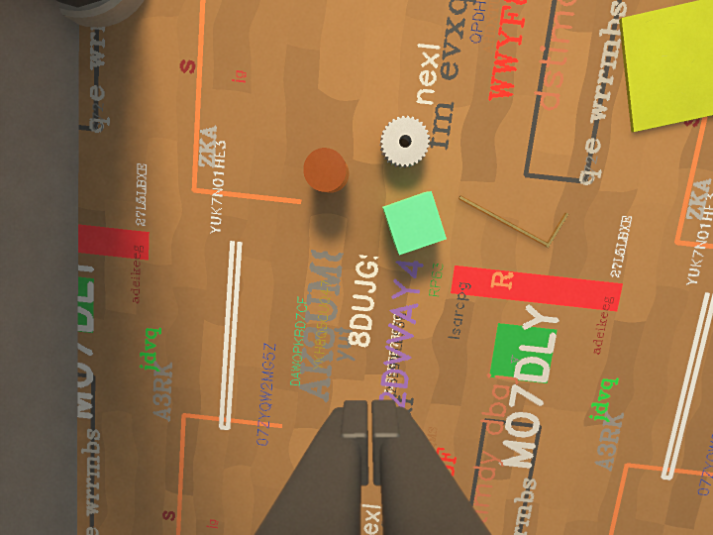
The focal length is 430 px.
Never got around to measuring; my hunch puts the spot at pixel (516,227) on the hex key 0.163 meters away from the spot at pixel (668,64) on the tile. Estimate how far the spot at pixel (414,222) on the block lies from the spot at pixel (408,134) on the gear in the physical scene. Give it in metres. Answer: About 0.061 meters.
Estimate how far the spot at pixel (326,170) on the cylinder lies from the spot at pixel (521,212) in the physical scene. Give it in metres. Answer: About 0.15 meters.
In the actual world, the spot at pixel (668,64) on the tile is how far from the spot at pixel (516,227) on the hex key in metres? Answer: About 0.15 meters.
